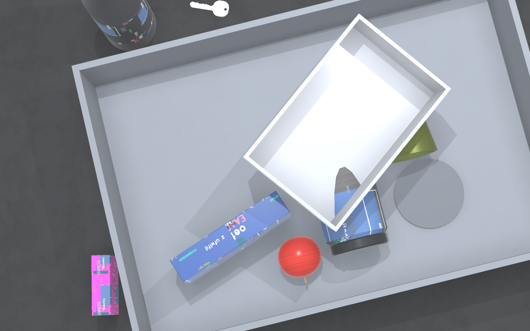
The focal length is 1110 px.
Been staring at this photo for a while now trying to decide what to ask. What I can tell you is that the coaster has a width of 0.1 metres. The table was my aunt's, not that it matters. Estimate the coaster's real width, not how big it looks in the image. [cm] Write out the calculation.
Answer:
Real size ~ 10.0 cm (your figure)
So the width is 10.0 cm.
